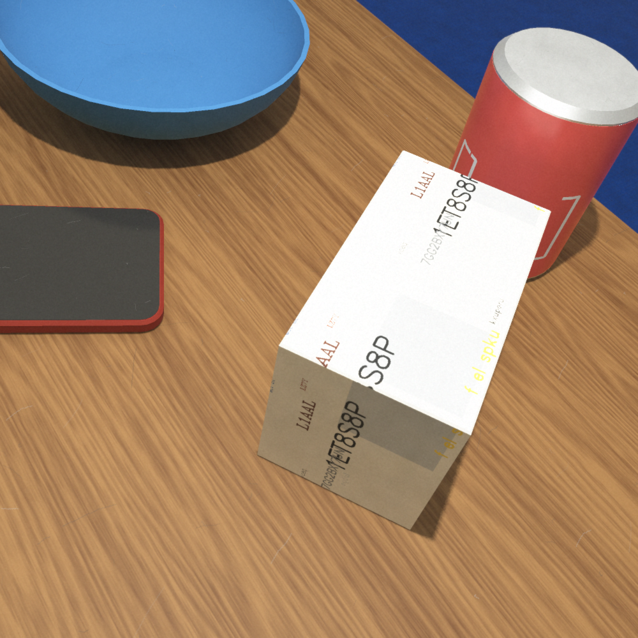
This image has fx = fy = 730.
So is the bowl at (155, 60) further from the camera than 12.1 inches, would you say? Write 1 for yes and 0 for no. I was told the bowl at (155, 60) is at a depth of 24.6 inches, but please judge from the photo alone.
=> 1
